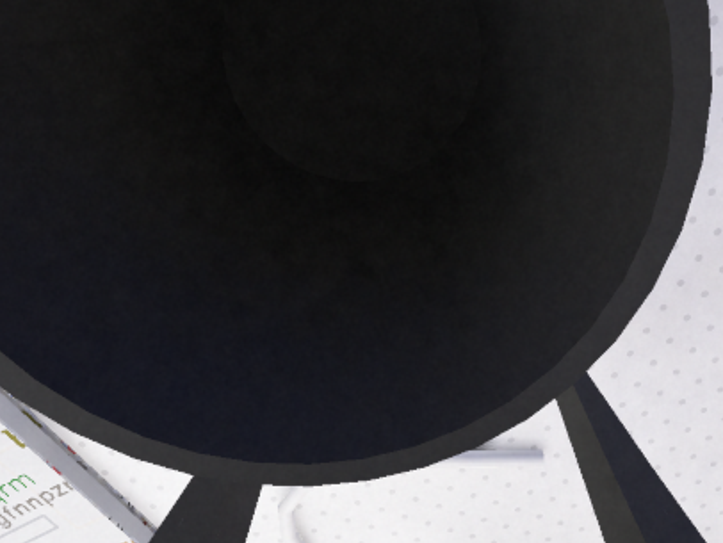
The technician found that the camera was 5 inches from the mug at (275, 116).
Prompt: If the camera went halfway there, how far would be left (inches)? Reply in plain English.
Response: That would be 2.5 inches.

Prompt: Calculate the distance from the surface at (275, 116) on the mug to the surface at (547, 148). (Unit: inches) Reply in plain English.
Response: I get 3 inches.

